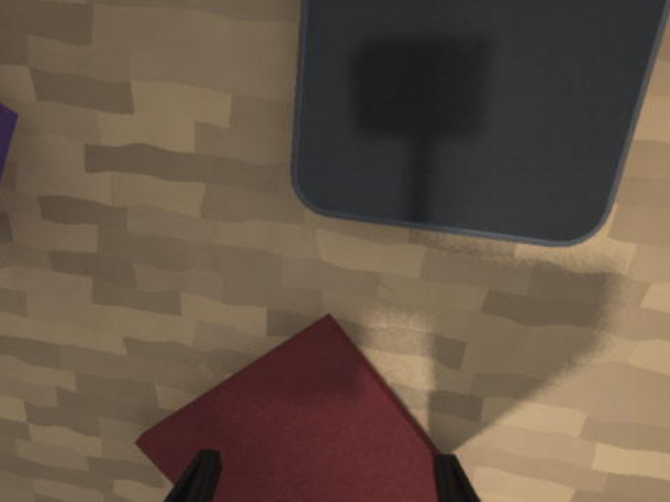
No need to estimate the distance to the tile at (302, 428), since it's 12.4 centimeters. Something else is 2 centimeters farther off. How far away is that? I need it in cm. 14.4 centimeters
